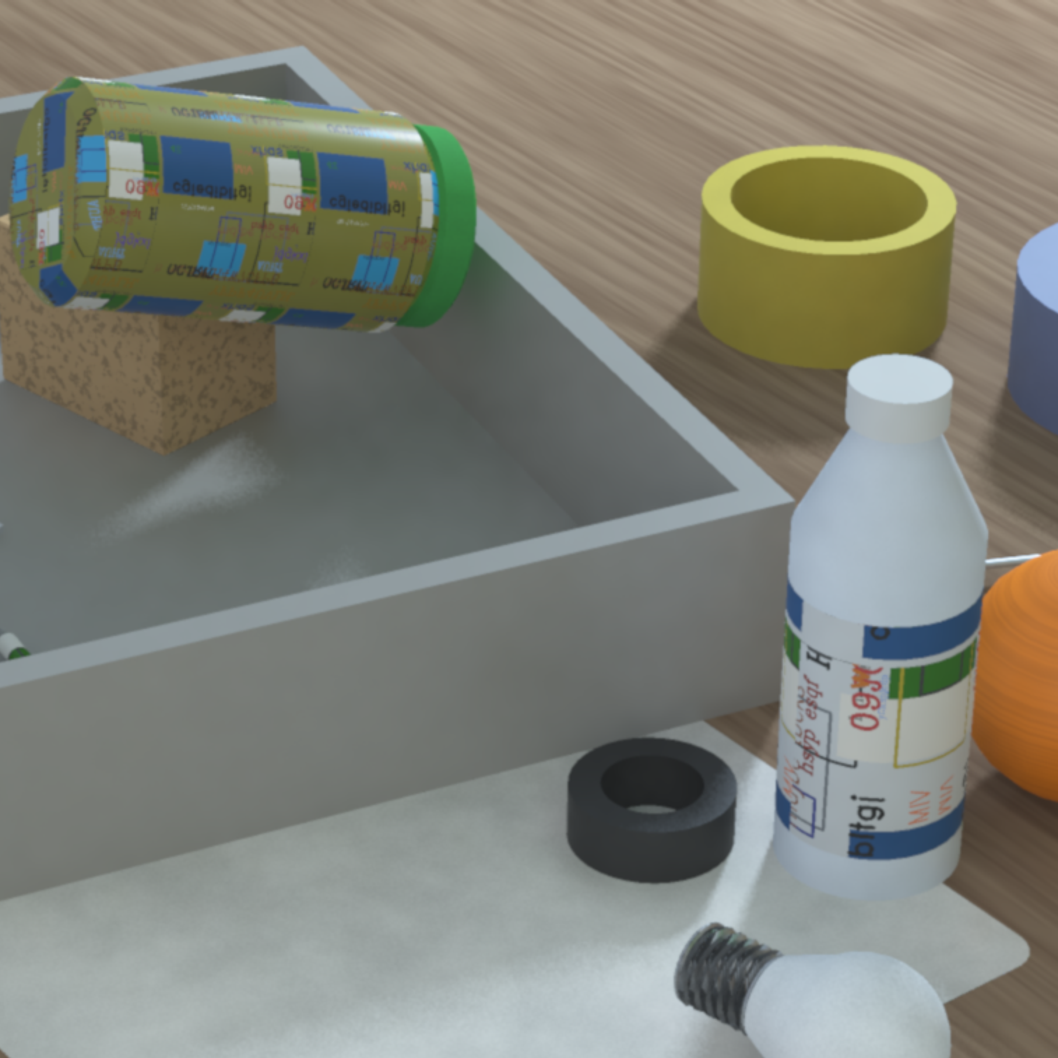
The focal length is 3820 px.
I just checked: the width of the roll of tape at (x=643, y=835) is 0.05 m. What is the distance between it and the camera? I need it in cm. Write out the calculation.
Physical size = 5.0 cm (your figure)
Endpoints: (568, 810), (735, 810)
Size in the image = 735 - 568 = 167 px
Distance = focal length · physical size / size in the image = 3820 · 5.0 / 167 = 114.4 cm
